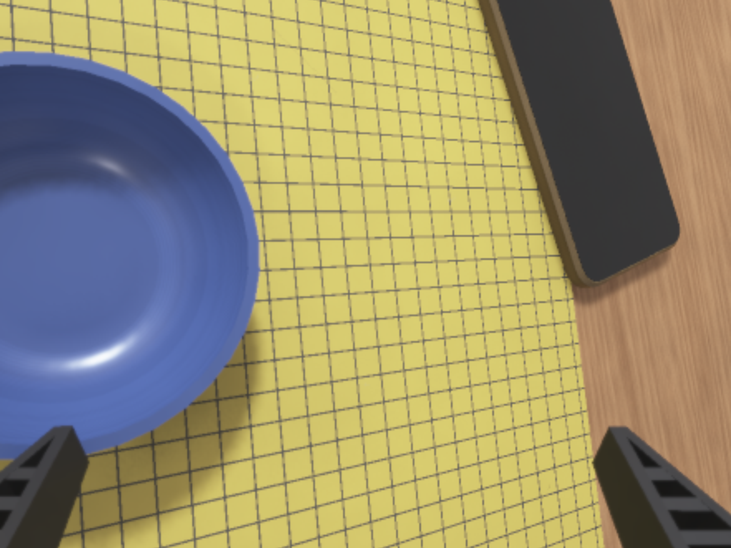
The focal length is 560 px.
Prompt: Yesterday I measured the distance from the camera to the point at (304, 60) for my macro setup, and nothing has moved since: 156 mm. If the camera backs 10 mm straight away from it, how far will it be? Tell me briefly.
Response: That would be 166 mm.

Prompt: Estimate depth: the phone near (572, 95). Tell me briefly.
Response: The camera sees the phone near (572, 95) at a depth of 199 mm.

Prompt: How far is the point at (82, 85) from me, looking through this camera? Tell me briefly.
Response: Along the camera's viewing axis, the point at (82, 85) is 110 mm out.

